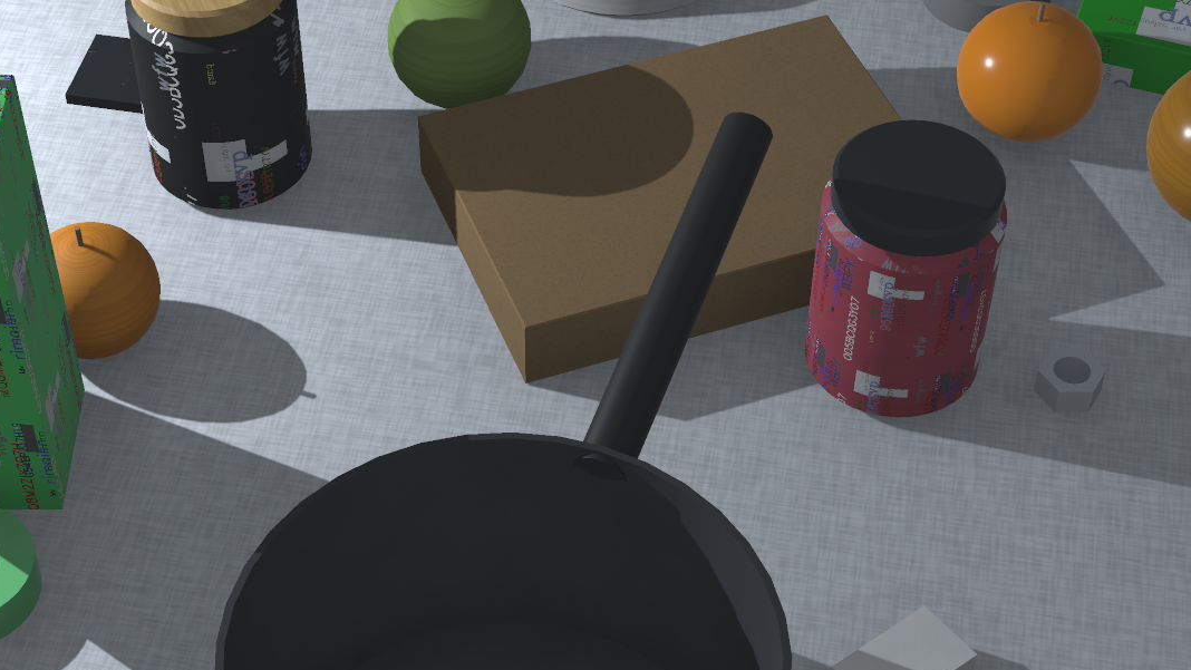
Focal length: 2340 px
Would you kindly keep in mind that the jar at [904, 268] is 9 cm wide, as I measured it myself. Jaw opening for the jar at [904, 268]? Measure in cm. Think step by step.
Physical size = 9.0 cm (from the question)
Answer: 9.0 cm
